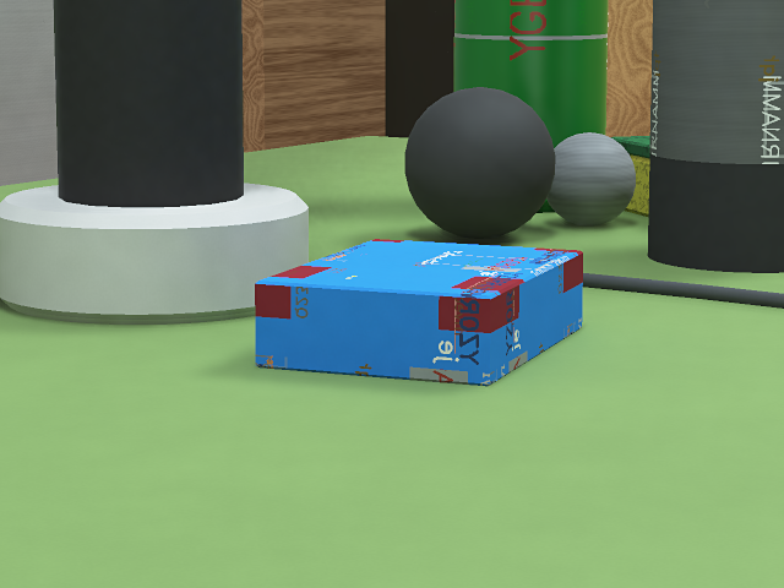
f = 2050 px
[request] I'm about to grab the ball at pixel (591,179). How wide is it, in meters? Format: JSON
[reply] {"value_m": 0.035}
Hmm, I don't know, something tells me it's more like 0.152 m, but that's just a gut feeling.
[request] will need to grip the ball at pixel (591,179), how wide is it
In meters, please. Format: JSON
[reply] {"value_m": 0.035}
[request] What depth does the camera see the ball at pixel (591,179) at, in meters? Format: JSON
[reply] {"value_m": 0.855}
